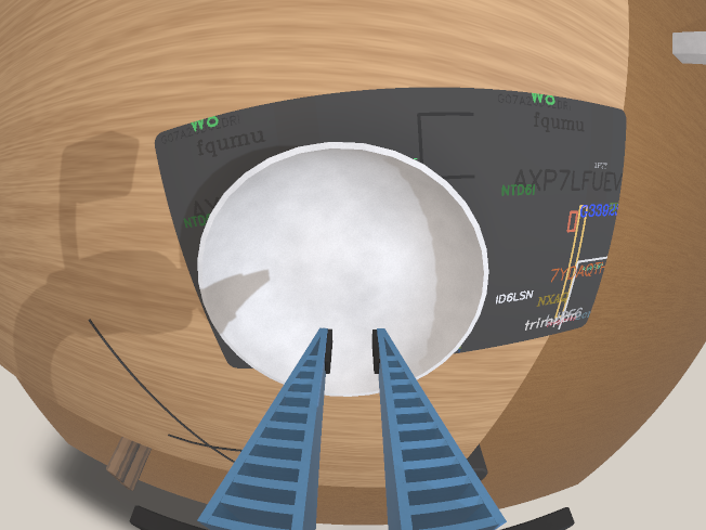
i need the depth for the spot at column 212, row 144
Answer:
Around 160mm.
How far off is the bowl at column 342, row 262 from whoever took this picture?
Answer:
Maybe 192mm.
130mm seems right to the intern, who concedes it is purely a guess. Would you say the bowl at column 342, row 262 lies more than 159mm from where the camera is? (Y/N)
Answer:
Y.
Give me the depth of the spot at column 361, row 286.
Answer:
It's roughly 201mm from the lens.
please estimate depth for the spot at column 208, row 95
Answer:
About 146mm.
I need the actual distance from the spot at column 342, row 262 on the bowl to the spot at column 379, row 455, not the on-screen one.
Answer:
About 275mm, straight-line.
